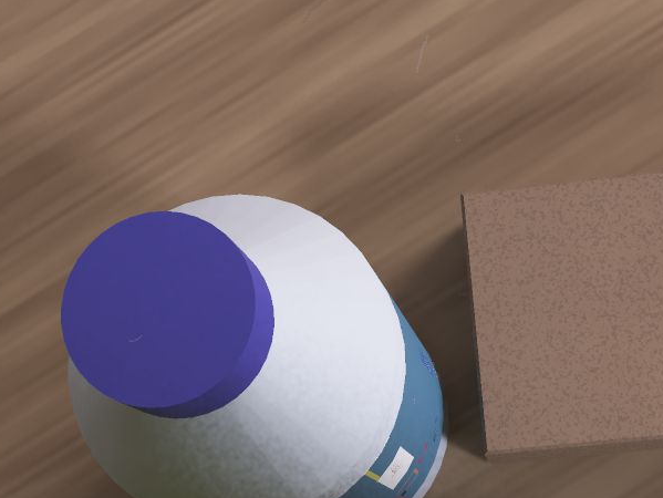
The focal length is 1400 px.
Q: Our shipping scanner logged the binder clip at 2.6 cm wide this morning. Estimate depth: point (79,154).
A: 37.5 cm
